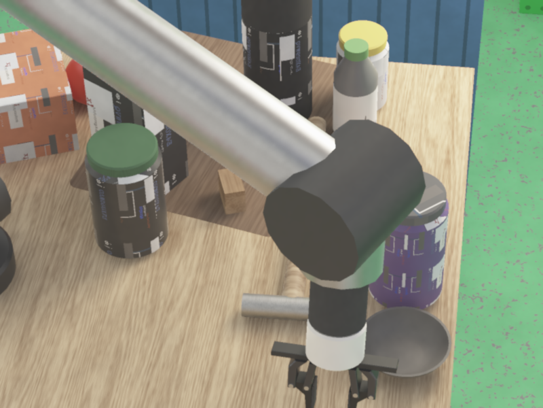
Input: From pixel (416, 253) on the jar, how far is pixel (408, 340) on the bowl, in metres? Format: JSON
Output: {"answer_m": 0.1}
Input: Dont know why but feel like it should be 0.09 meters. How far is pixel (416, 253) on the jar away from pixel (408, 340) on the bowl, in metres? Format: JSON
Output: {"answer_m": 0.1}
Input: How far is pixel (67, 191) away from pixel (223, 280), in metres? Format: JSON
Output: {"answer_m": 0.25}
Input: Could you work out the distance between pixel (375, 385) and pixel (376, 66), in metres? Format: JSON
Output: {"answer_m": 0.6}
